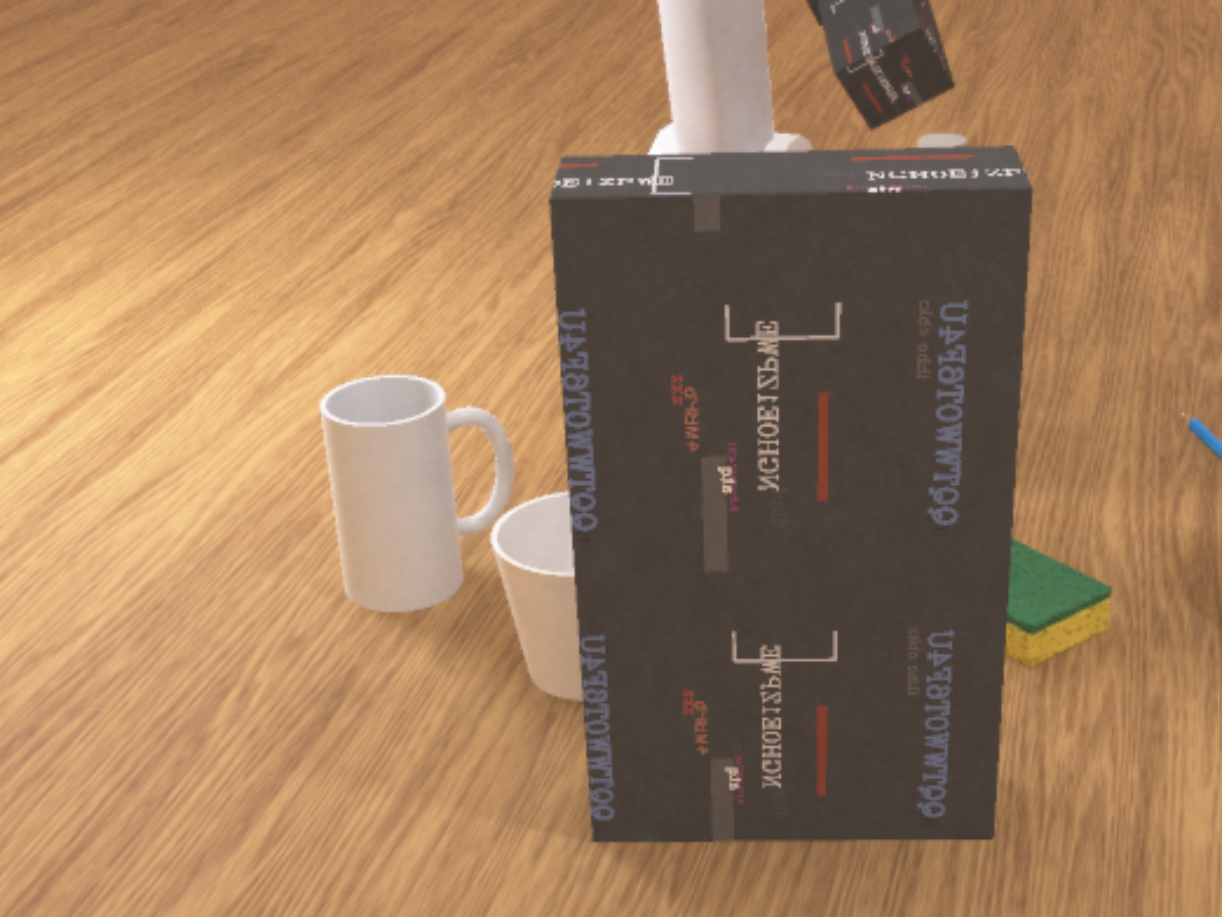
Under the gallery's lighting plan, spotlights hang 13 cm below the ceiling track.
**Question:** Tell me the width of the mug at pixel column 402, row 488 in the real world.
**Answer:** roughly 10.2 cm

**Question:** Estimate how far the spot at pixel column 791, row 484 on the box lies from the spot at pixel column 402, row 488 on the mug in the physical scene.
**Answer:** roughly 31 cm

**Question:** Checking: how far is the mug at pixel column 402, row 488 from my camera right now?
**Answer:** roughly 100.5 cm

